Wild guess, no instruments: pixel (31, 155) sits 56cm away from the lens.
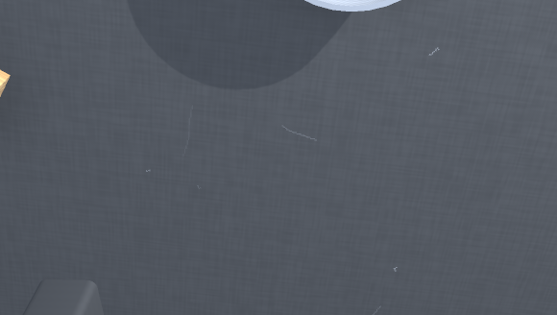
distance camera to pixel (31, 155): 46.2cm
